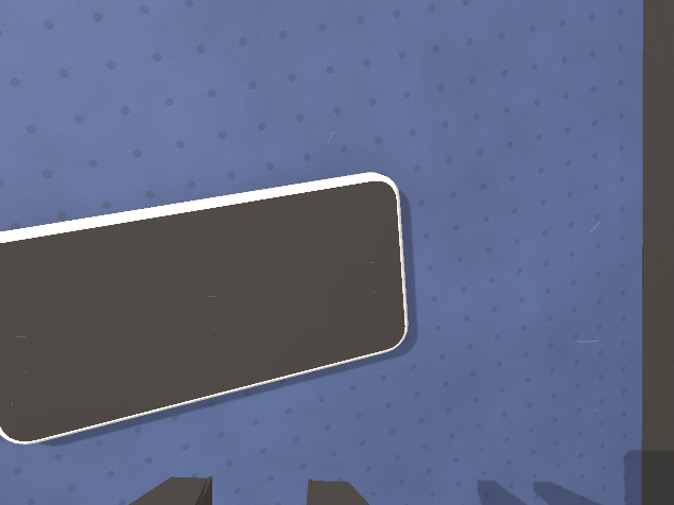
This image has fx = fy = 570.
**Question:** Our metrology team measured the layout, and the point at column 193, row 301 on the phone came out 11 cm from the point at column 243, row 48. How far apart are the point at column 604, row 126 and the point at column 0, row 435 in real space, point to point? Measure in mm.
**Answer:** 332 mm

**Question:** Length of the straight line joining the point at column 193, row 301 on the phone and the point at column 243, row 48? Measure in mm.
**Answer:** 110 mm

